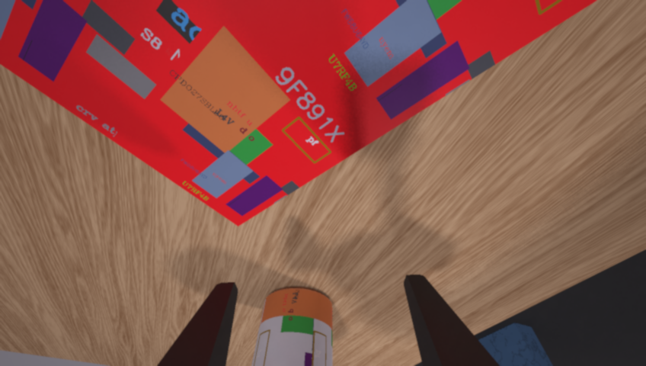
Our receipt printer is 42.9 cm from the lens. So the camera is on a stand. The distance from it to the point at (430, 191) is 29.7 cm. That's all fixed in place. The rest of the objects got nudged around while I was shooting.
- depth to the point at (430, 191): 29.7 cm
